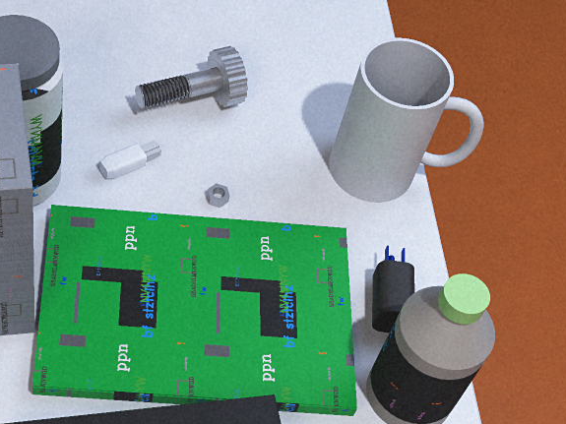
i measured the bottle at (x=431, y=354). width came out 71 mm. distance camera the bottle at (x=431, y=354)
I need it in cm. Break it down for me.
Real span = 7.1 cm (your figure)
Opposite edges: (392, 325), (474, 377)
Apparent span = sqrt((474 - 392)**2 + (377 - 325)**2) = 97 px
Focal length ~ 1170 px
Depth = focal length * real span / apparent span = 1170 * 7.1 / 97 = 85.6 cm
